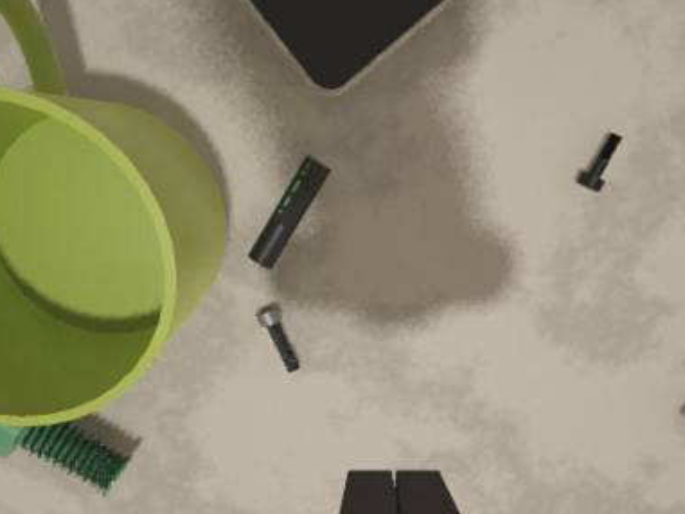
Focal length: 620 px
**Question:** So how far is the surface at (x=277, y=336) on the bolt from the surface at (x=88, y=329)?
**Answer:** 74 millimeters.

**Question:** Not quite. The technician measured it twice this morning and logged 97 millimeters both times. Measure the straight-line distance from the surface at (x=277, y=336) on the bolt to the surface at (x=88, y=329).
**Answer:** 97 millimeters.

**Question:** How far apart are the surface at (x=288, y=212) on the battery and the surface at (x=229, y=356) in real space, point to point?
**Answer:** 86 millimeters.

